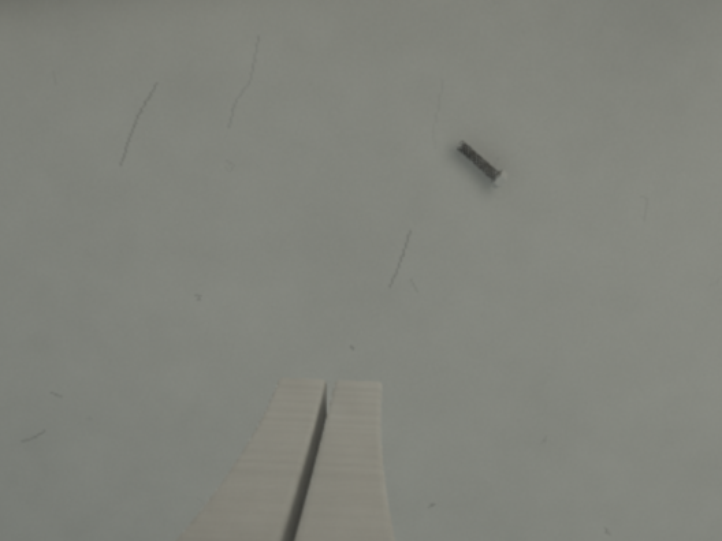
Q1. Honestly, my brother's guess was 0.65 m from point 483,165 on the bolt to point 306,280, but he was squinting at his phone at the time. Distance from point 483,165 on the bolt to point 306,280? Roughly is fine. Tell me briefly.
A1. I'd say 0.06 m.

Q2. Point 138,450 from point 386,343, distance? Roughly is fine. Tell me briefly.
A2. My estimate is 0.09 m.

